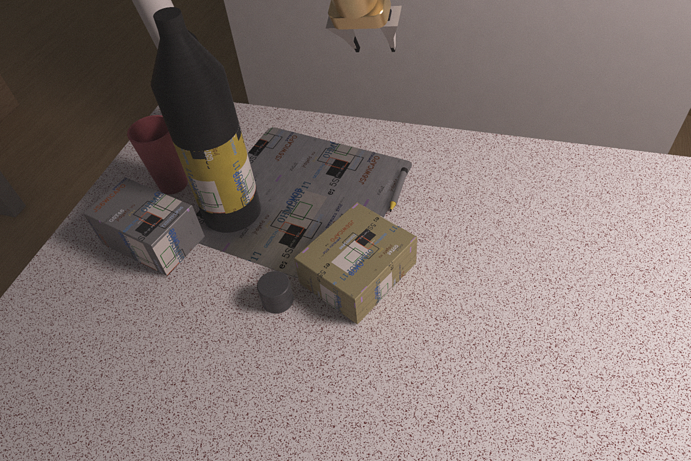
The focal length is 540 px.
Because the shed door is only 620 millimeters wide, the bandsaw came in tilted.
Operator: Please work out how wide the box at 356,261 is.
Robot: 134 millimeters.
